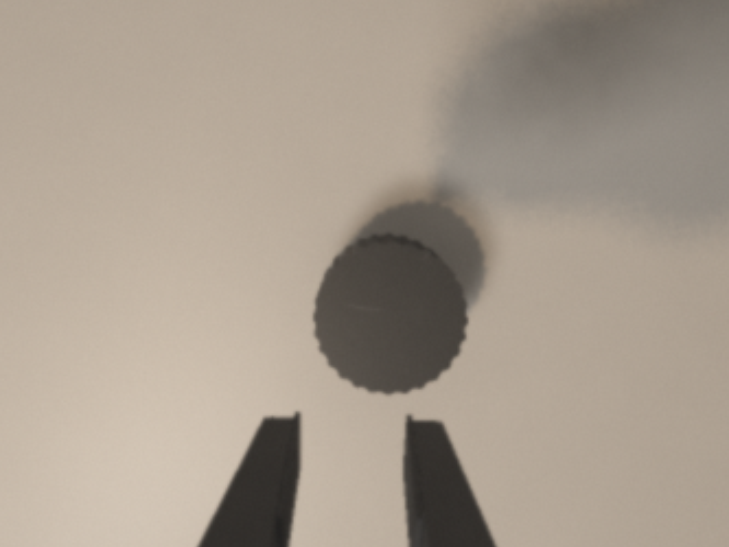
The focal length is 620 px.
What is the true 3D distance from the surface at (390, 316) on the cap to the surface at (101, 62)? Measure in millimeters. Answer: 125 mm.
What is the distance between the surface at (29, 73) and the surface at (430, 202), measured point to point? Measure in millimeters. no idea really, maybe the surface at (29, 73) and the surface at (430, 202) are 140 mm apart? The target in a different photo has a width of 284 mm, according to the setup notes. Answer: 137 mm.
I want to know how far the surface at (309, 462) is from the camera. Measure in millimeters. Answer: 220 mm.
